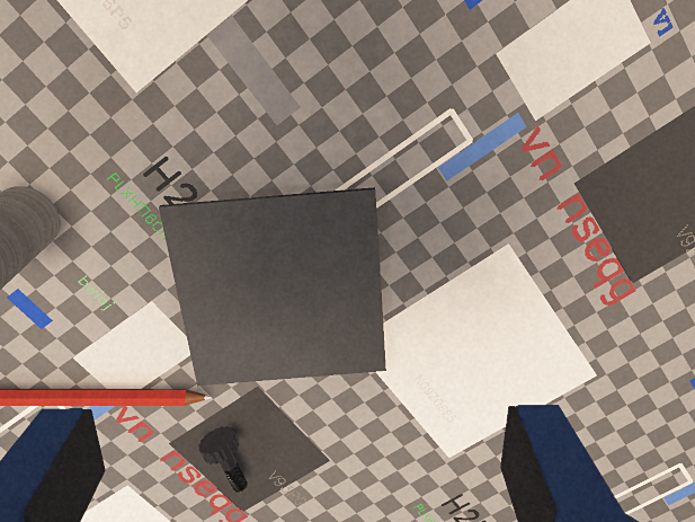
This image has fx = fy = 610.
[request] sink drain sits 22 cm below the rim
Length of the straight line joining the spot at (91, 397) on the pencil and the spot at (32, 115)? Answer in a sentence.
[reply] It comes to 13.4 cm.
